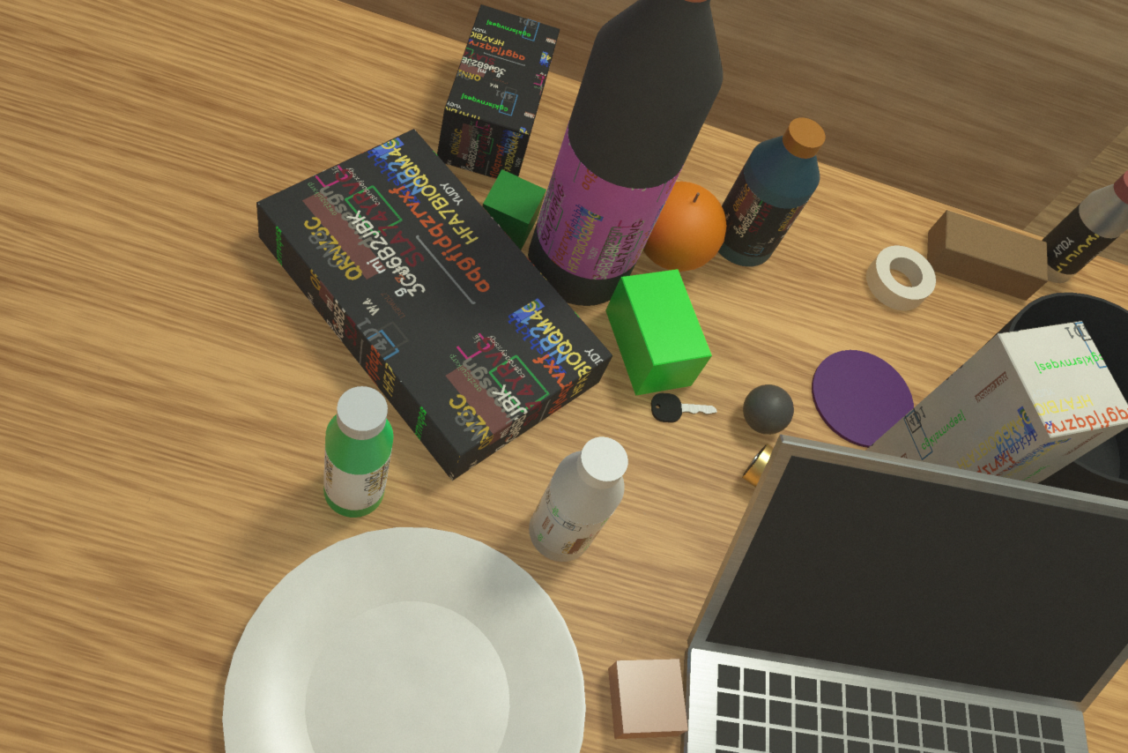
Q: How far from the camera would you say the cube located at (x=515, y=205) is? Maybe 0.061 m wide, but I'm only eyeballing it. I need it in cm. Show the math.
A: Actual span: about 4.4 cm
Edge pixels: (487, 196), (536, 221)
Span in pixels = sqrt((536 - 487)^2 + (221 - 196)^2) = 55 px
Focal length: about 1030 px
Distance = focal length * actual span / span in pixels = 1030 * 4.4 / 55 = 82.4 cm
